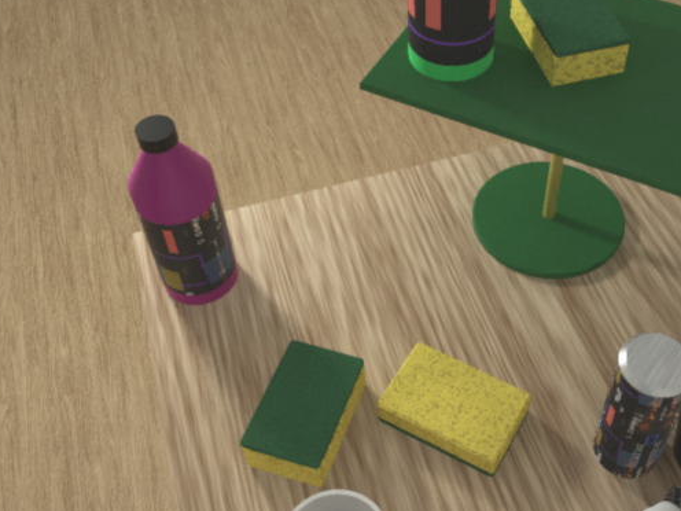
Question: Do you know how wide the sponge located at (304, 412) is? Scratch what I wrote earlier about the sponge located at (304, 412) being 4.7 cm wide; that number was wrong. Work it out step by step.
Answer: Distance from the camera ~ 69.7 cm
Edges: (264, 394), (346, 429)
Apparent span = sqrt((346 - 264)**2 + (429 - 394)**2) = 89 px
Focal length ~ 890 px
Physical span = distance from the camera * apparent span / focal length = 69.7 * 89 / 890 = 7.0 cm
